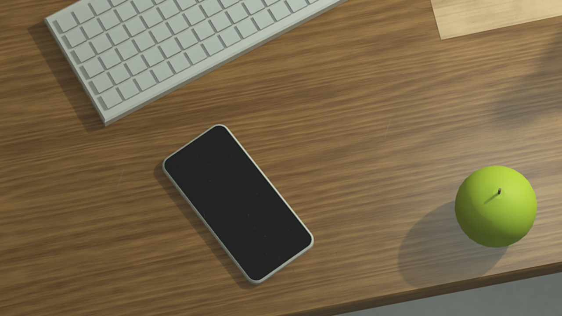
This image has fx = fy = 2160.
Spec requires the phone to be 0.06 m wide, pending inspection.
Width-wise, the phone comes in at 0.08 m.
